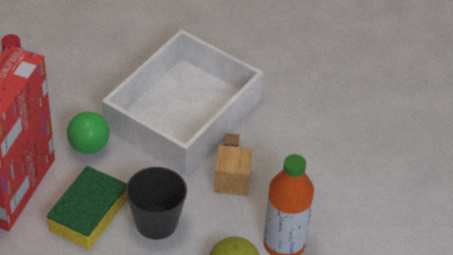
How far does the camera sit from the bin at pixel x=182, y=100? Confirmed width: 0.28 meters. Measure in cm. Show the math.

Real size = 28.0 cm, as given
Endpoints: (135, 146), (228, 53)
Size in pixels = √((228 - 135)² + (146 - 53)²) = 132 px
Focal length ≈ 1160 px
Depth = focal length × real size / size in pixels = 1160 × 28.0 / 132 = 246.1 cm
